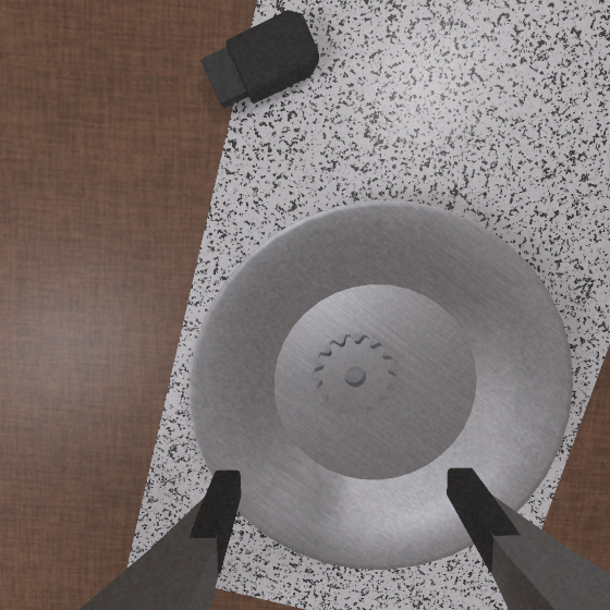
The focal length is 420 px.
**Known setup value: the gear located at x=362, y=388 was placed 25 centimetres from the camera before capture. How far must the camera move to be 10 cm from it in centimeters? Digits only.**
15

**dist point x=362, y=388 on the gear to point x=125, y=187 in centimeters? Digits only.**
18.3

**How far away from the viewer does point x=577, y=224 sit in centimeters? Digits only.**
25

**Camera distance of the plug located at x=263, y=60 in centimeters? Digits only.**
22

